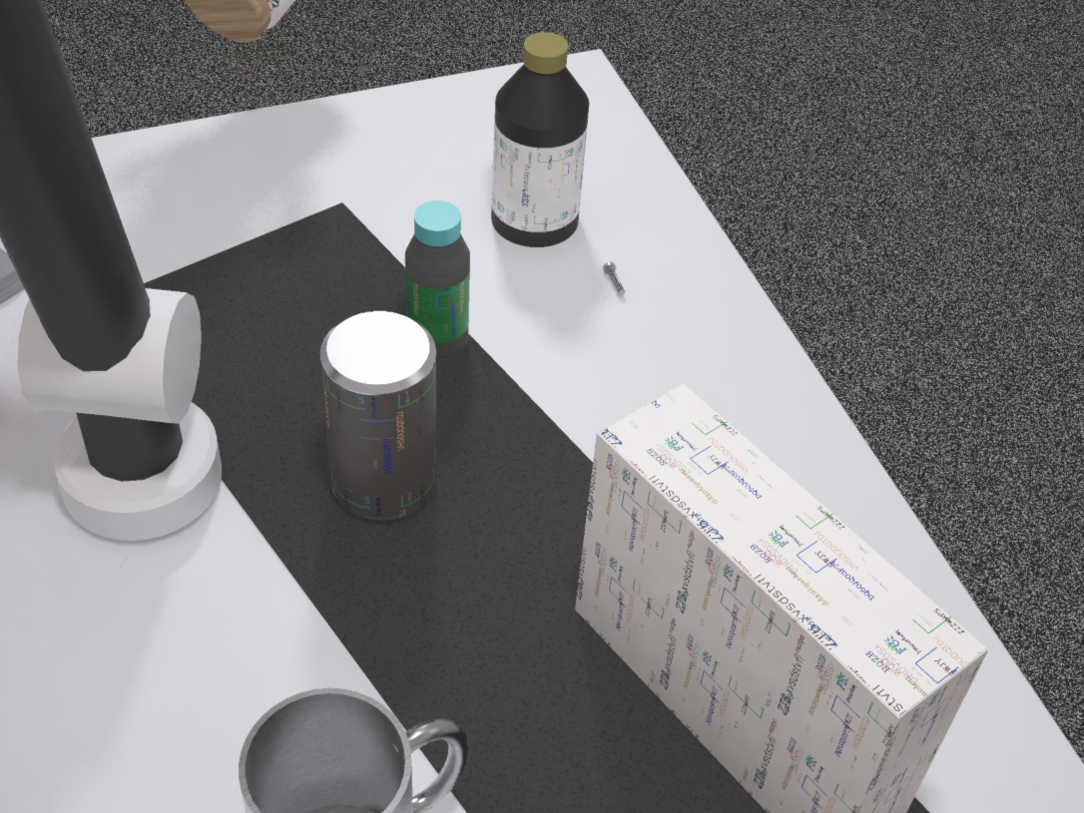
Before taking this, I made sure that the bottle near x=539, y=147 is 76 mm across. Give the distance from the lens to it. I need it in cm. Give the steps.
Real size: about 7.6 cm, as given
Opposite edges: (494, 137), (585, 142)
Apparent size = sqrt((585 - 494)^2 + (142 - 137)^2) = 91 px
Focal length: about 1460 px
Distance from the camera = focal length * real size / apparent size = 1460 * 7.6 / 91 = 121.9 cm
